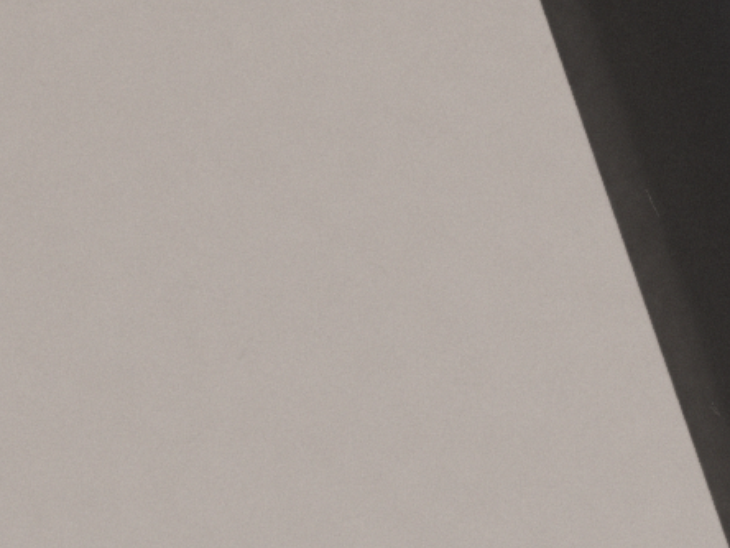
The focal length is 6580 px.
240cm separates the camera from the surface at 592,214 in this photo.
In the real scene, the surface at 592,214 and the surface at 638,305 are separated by 4.8cm, point to point.
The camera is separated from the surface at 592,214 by 240cm.
